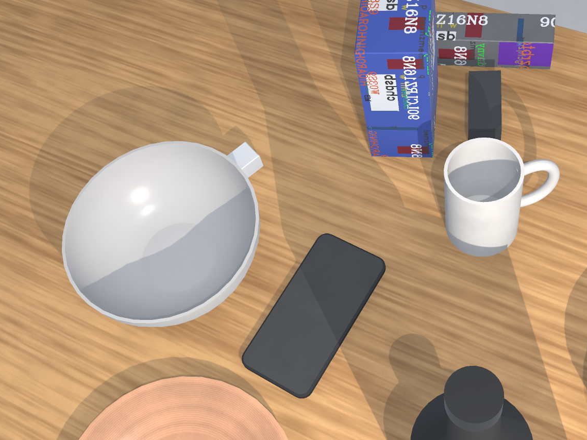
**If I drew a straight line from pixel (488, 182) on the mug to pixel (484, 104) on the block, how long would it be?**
About 8.8 cm.

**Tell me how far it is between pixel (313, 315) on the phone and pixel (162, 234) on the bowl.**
About 18.2 cm.

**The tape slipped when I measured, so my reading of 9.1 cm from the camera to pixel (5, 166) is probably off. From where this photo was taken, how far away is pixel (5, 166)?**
About 94.1 cm.

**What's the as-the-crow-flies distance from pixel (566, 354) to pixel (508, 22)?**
About 33.6 cm.

